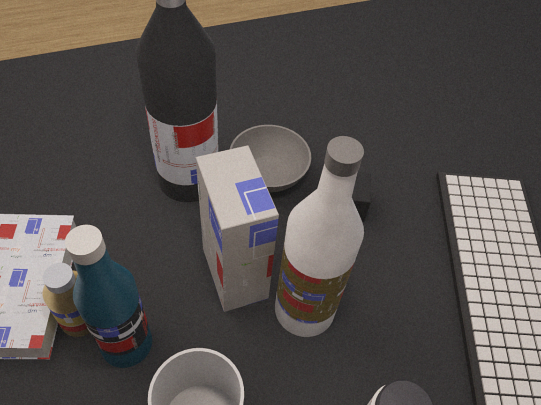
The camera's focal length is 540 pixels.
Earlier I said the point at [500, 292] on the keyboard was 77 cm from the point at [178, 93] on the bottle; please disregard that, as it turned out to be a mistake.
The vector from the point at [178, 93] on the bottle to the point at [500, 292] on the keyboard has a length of 47.3 cm.
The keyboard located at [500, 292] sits 69 cm from the camera.
